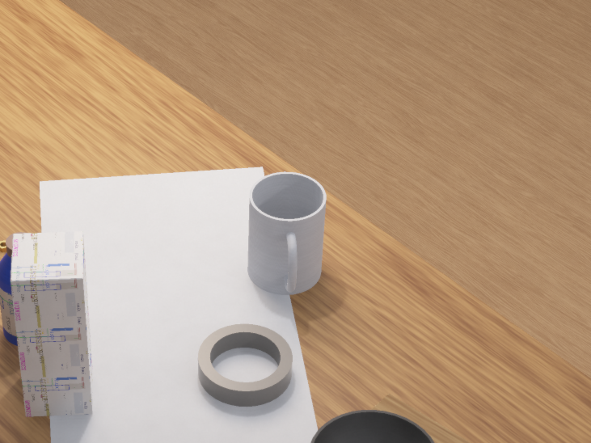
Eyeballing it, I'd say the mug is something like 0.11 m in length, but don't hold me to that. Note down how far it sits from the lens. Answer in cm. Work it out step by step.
Actual size ~ 13.9 cm
Opposite edges: (285, 294), (288, 172)
Size in pixels = sqrt((288 - 285)**2 + (294 - 172)**2) = 122 px
Focal length ~ 1580 px
Depth = focal length * actual size / size in pixels = 1580 * 13.9 / 122 = 180.0 cm
